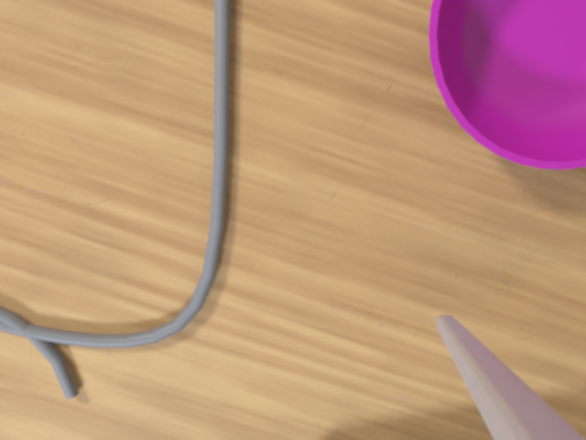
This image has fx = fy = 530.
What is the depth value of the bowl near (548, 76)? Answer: 23.1 centimeters
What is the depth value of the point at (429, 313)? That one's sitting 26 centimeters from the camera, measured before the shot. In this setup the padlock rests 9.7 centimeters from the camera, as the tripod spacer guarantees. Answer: 26 centimeters
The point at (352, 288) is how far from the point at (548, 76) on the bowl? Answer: 12.6 centimeters
